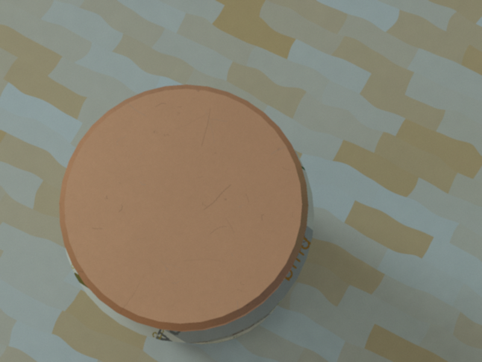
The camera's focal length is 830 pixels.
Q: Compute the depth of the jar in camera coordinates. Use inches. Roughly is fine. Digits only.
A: 9
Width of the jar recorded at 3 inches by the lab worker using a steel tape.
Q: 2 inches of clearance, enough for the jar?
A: No
